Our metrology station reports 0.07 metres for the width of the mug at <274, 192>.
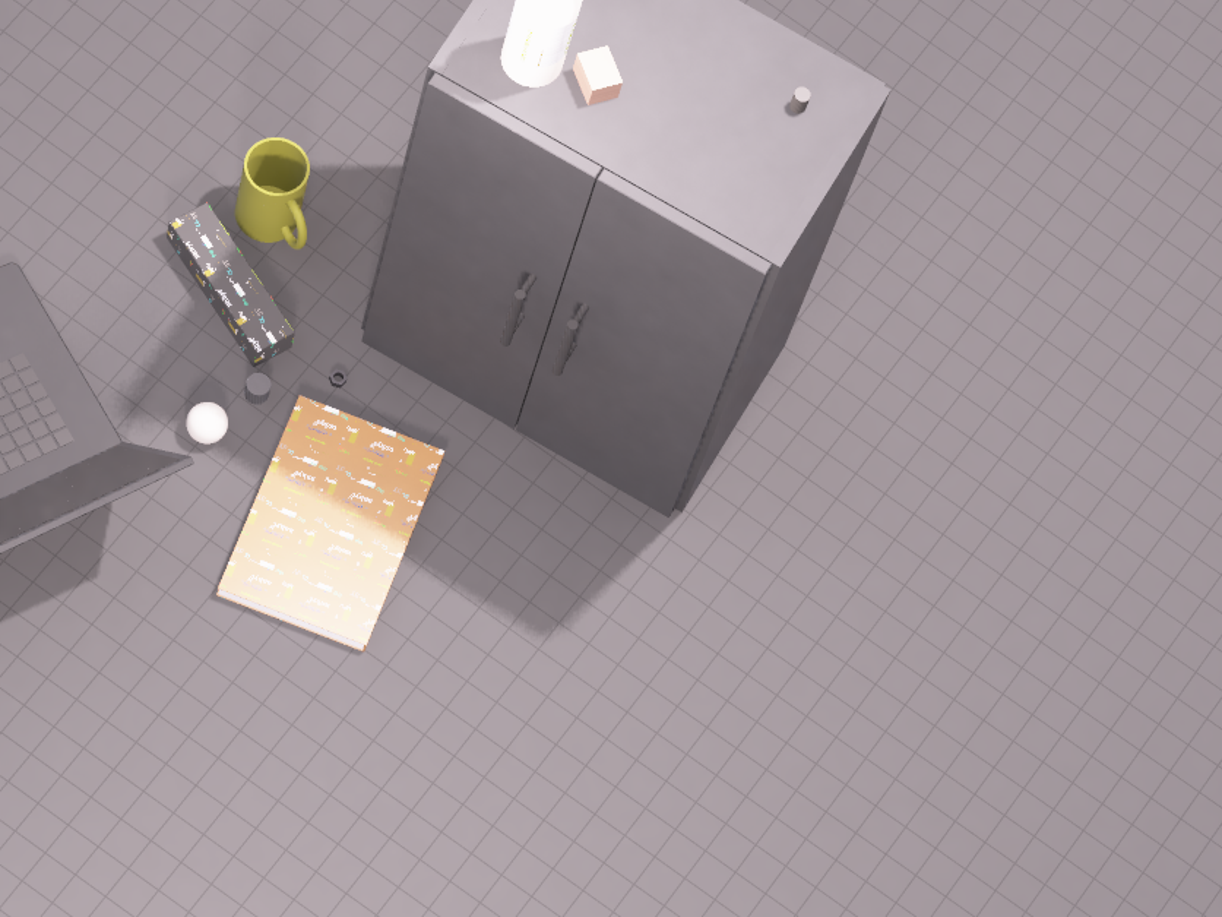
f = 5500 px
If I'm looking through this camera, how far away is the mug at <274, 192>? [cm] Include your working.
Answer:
Physical size = 7.0 cm (given)
Endpoints: (239, 191), (305, 194)
Apparent size = sqrt((305 - 239)**2 + (194 - 191)**2) = 66 px
Distance = focal length * physical size / apparent size = 5500 * 7.0 / 66 = 583.3 cm
